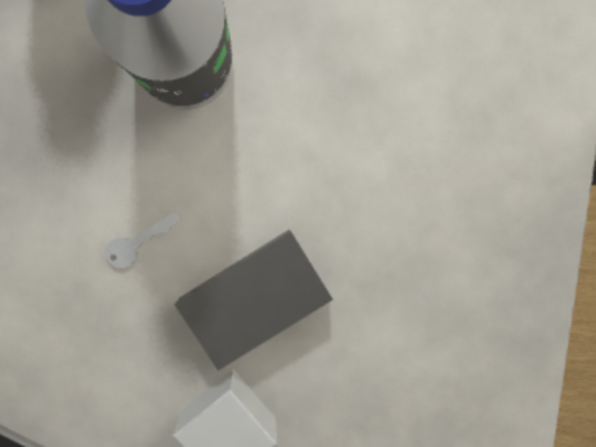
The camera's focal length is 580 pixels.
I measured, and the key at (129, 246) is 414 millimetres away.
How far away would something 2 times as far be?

It works out to 828 millimetres.

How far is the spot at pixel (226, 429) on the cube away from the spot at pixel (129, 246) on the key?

It comes to 146 millimetres.

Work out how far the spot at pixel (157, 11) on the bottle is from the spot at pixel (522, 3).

It comes to 286 millimetres.

